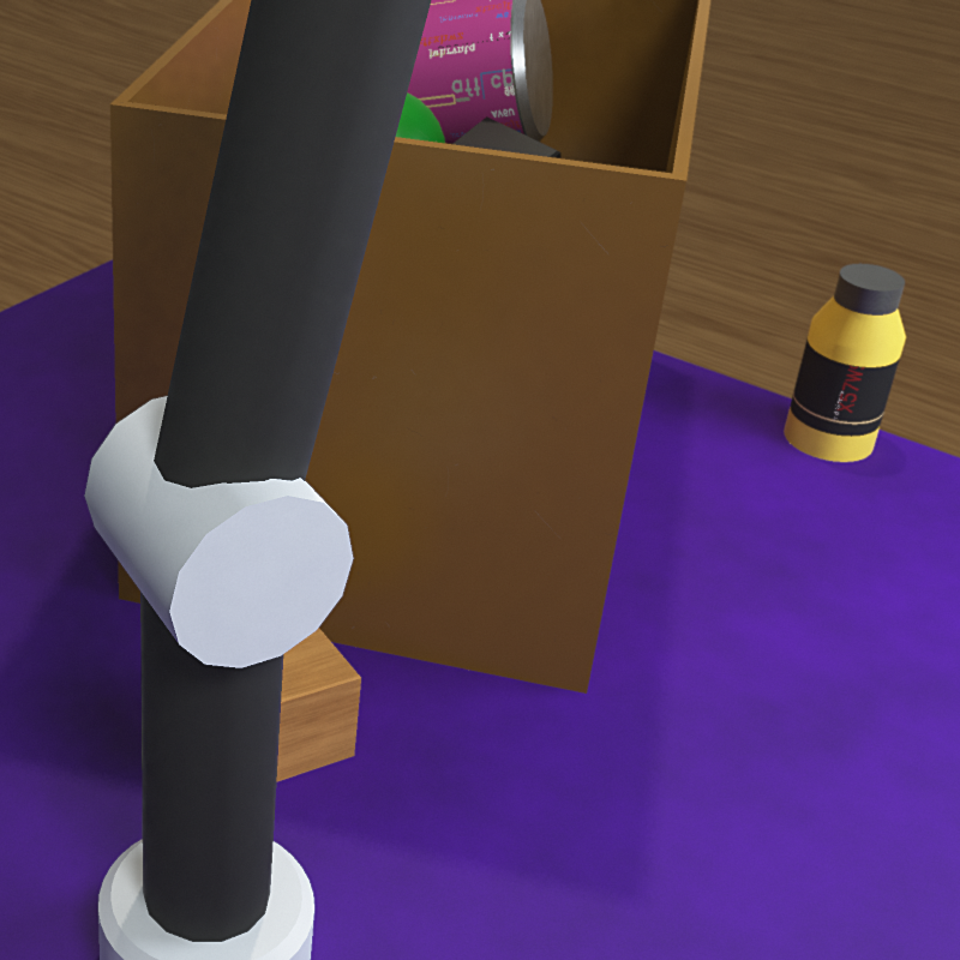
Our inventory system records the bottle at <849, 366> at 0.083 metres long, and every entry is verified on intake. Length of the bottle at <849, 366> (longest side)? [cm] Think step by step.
True size = 8.3 cm (given)
Answer: 8.3 cm
